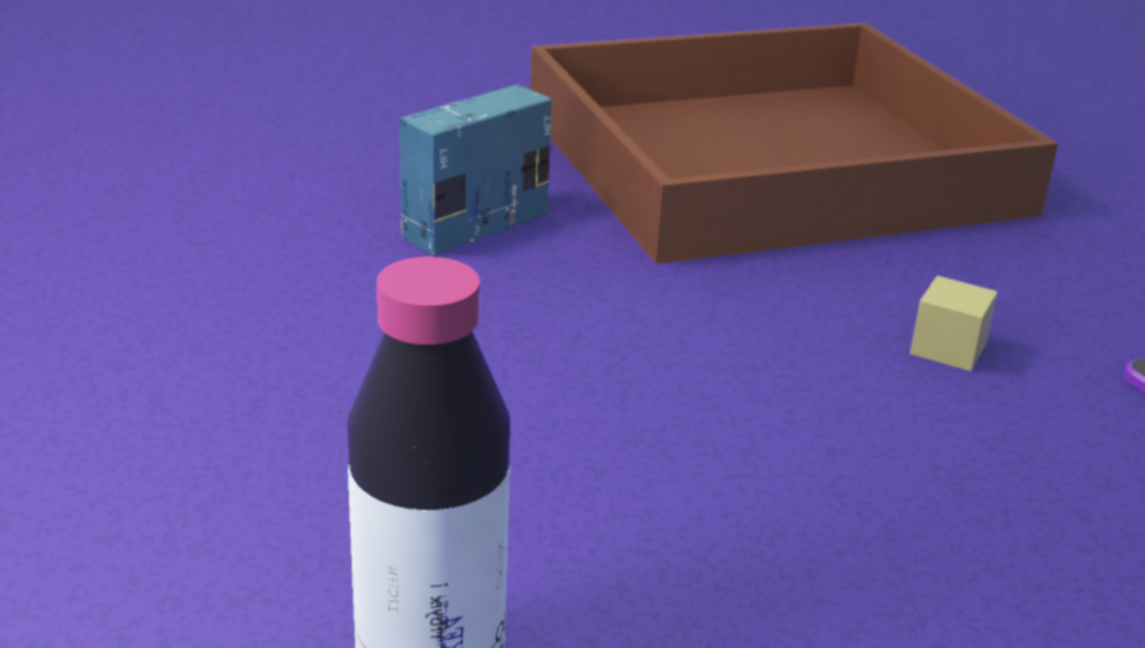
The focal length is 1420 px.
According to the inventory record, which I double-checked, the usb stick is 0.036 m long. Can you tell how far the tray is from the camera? 0.972 m
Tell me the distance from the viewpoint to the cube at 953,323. 0.696 m
